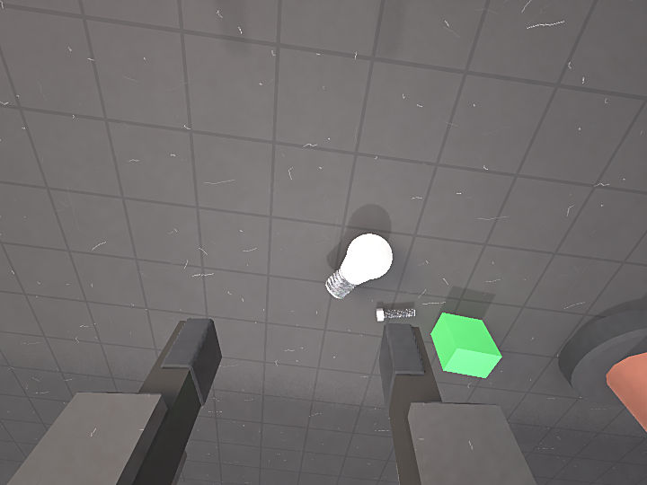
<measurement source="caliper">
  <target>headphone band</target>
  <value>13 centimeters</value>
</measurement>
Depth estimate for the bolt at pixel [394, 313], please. About 24 centimeters.
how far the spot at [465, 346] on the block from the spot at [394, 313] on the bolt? roughly 5 centimeters
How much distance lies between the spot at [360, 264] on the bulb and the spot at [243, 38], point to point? That's roughly 14 centimeters.
